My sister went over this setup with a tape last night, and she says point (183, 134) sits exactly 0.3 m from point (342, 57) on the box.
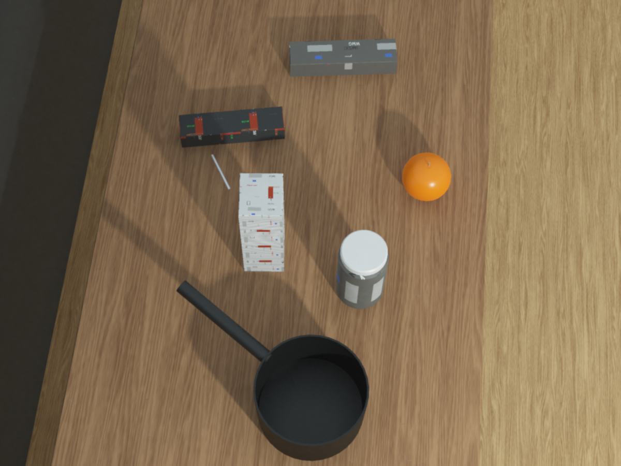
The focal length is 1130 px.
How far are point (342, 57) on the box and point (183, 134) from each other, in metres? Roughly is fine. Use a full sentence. Between point (342, 57) on the box and point (183, 134), the distance is 0.3 m.
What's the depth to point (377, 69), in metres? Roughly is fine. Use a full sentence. Point (377, 69) sits 1.9 m from the camera.
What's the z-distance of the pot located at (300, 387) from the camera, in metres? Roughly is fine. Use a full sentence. In camera coordinates, the pot located at (300, 387) has a depth of 1.7 m.
